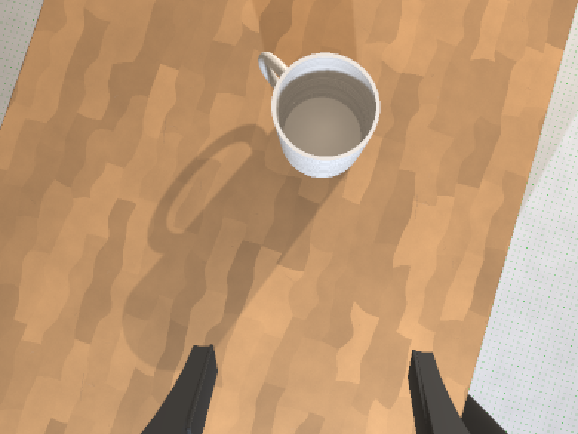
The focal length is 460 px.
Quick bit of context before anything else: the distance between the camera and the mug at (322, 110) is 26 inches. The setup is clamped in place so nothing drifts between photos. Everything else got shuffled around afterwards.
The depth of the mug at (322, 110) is 26 inches.
